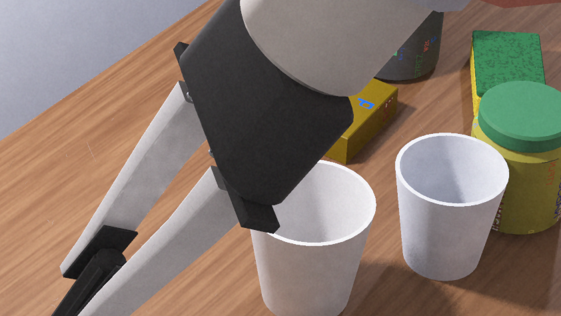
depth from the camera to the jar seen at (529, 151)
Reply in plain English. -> The distance from the camera to the jar seen at (529, 151) is 115.3 centimetres.
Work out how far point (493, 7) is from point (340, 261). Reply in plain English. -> The straight-line distance between point (493, 7) and point (340, 261) is 43.4 centimetres.
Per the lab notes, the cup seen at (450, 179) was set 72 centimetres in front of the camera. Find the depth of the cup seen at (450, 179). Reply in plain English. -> Measured from the camera, the cup seen at (450, 179) is 72 centimetres away.
